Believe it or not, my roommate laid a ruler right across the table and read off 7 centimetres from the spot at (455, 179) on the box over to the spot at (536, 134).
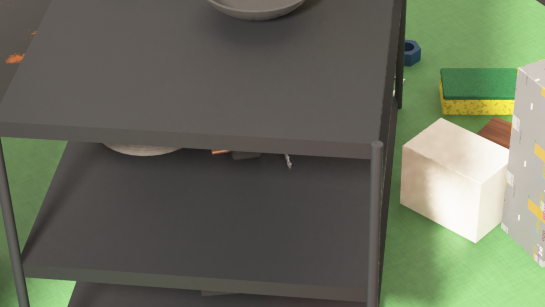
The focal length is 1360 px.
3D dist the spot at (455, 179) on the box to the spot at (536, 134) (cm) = 7
